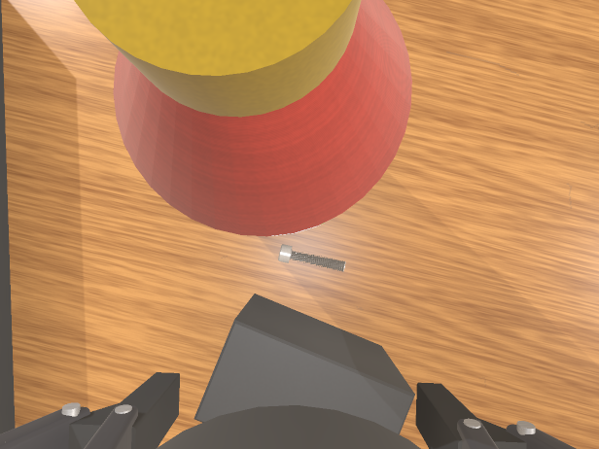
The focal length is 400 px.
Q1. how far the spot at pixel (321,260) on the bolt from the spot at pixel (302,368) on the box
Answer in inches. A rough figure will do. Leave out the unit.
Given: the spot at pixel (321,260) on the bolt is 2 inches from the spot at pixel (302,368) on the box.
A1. 2

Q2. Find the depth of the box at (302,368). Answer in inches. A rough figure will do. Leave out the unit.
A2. 4

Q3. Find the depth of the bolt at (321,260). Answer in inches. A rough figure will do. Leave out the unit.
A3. 6

